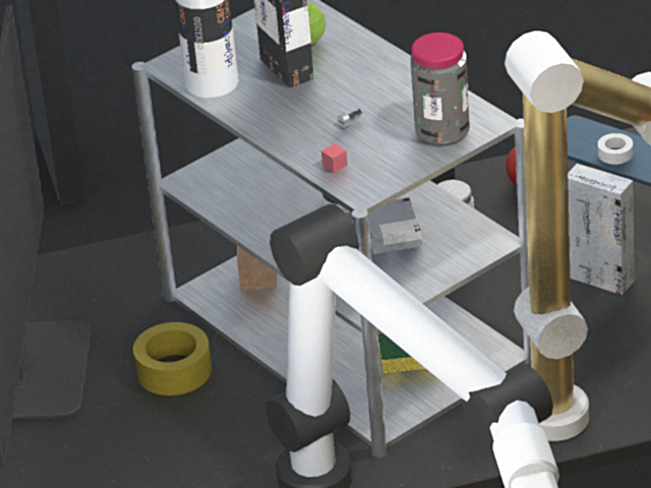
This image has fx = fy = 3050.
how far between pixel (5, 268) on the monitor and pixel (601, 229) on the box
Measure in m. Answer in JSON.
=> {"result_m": 0.89}
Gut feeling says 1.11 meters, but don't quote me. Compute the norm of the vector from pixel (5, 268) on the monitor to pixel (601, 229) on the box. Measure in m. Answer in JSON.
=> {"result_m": 0.89}
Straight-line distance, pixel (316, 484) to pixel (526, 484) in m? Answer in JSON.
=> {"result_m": 0.49}
